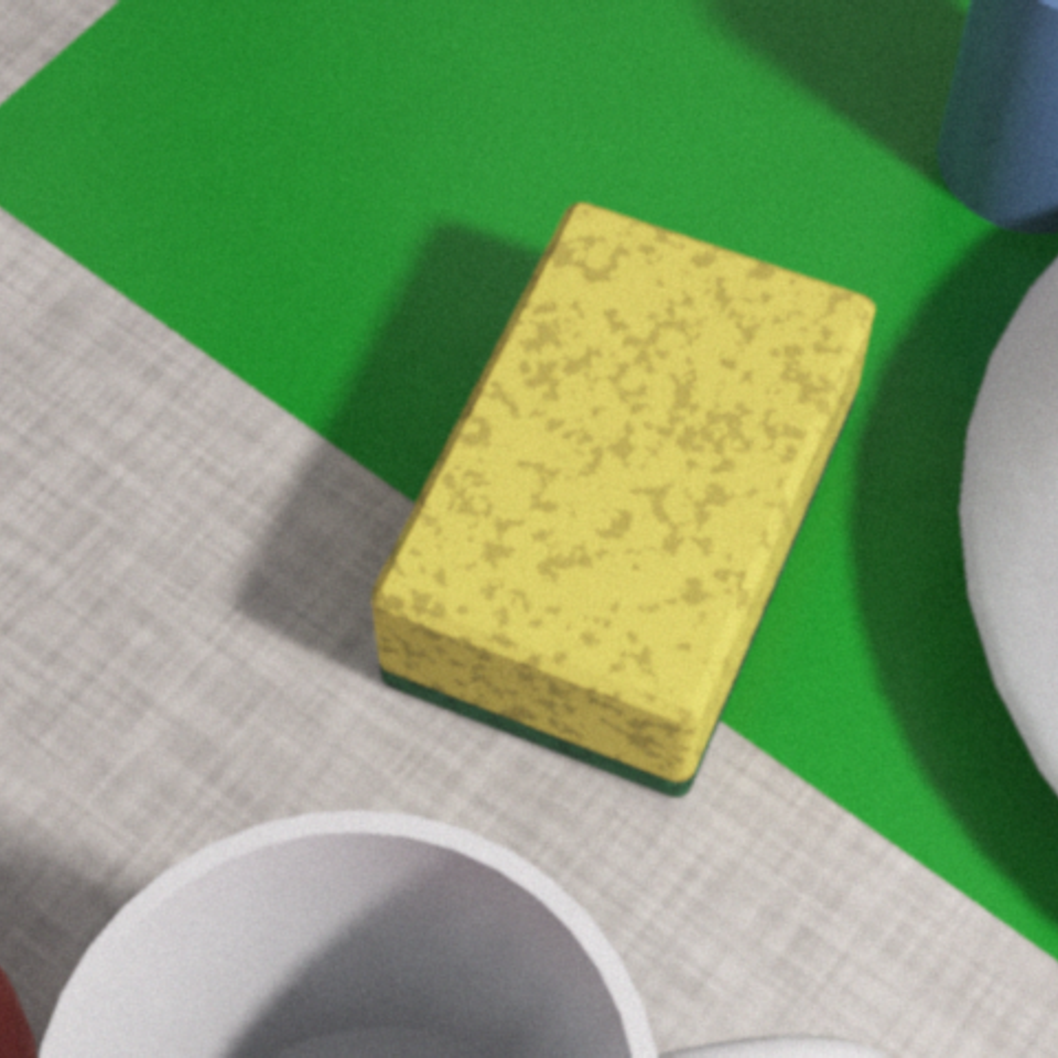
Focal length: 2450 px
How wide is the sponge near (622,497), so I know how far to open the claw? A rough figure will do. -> My estimate is 6 centimetres.
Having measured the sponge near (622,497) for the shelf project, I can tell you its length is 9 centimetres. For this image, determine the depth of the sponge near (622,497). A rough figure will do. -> The depth is 39 centimetres.
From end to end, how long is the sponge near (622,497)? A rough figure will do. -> 9 centimetres end to end.
